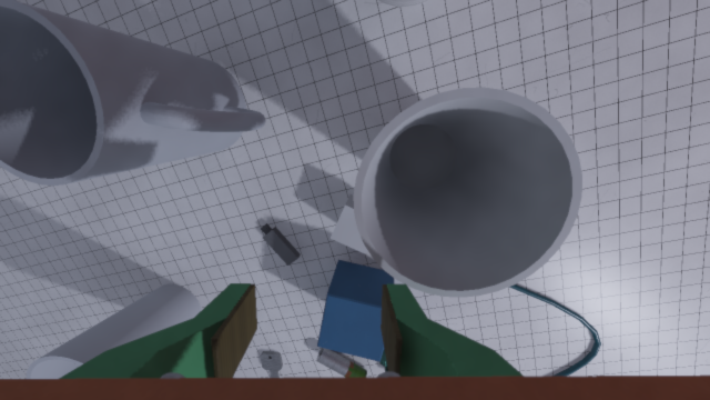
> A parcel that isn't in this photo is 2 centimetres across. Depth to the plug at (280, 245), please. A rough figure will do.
The distance between the lens and the plug at (280, 245) is 23 centimetres.
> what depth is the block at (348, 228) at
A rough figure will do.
Relative to the camera, the block at (348, 228) sits at a depth of 20 centimetres.
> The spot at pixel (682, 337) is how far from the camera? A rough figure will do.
The range from the camera to the spot at pixel (682, 337) is 23 centimetres.
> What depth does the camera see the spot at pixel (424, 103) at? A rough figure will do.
The distance between the lens and the spot at pixel (424, 103) is 9 centimetres.
